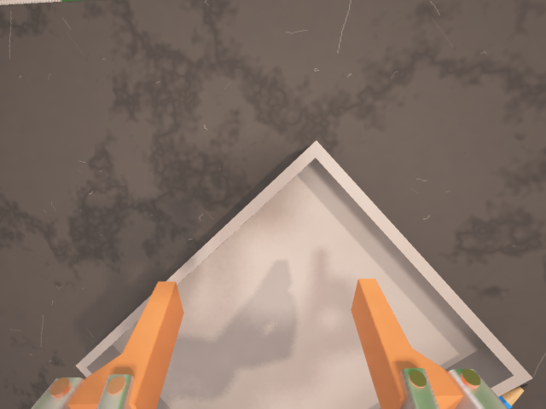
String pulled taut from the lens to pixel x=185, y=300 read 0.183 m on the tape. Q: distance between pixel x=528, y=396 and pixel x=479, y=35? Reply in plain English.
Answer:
0.19 m
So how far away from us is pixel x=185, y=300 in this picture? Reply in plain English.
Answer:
0.183 m from the camera.
